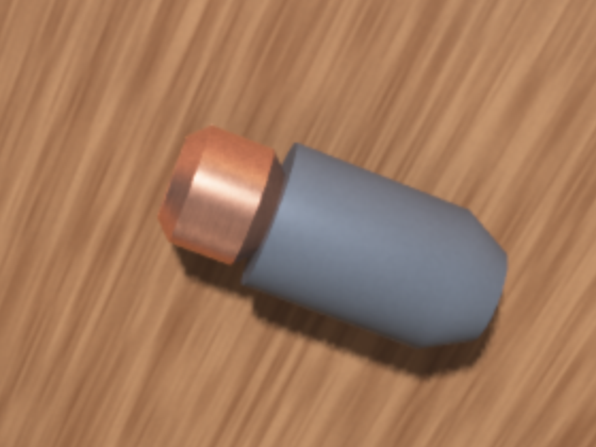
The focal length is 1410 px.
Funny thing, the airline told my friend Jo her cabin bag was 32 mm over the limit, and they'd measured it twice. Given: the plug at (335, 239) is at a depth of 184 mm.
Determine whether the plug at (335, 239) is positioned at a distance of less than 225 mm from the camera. Yes.
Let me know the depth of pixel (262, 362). Around 217 mm.
